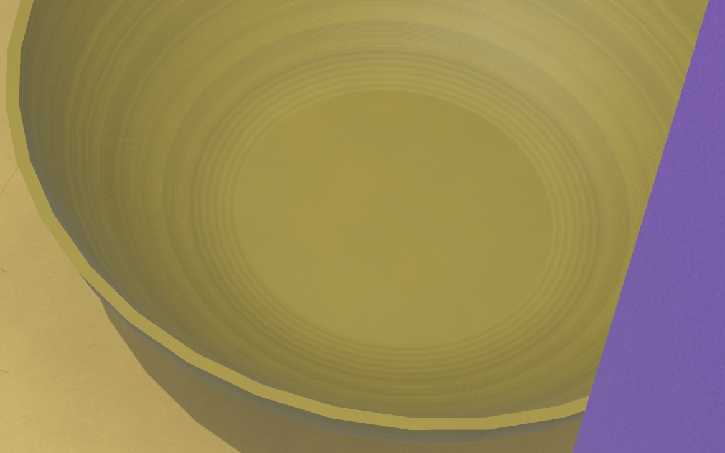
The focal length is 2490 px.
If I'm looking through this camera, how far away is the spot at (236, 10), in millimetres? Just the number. 629
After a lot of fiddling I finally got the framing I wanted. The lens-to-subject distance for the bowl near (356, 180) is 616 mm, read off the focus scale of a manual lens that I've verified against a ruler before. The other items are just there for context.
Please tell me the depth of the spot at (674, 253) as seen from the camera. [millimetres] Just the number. 363
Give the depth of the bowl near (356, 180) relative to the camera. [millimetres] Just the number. 616
